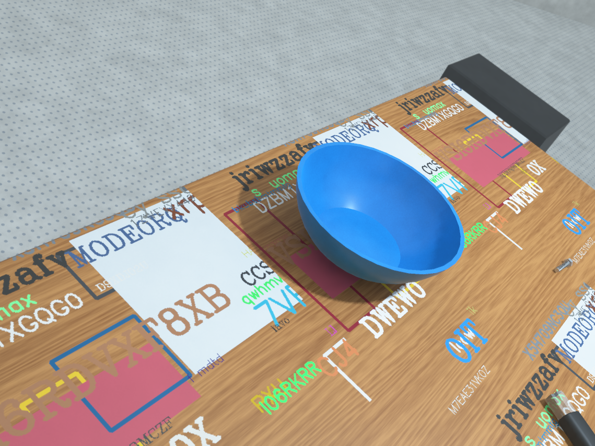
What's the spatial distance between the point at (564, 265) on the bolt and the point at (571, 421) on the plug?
approx 16.6 cm

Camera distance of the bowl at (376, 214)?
The depth is 51 cm.

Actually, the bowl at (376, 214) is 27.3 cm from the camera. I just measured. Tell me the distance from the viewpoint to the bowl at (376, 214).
It's 27.3 cm.

